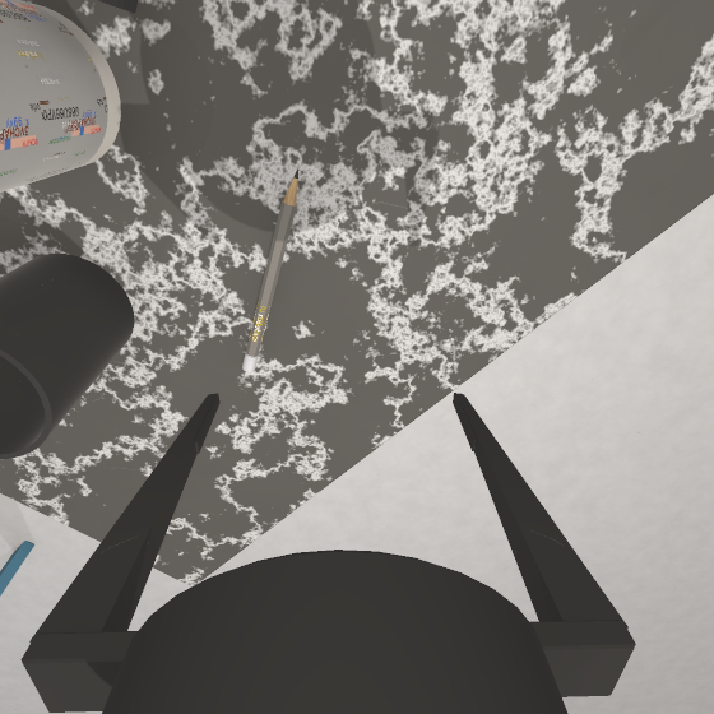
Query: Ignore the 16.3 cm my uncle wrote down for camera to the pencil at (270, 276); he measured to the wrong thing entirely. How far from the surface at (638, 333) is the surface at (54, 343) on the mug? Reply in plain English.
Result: Straight-line distance, the surface at (54, 343) on the mug to the surface at (638, 333): 129.5 cm.
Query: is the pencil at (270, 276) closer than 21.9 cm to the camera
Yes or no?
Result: No
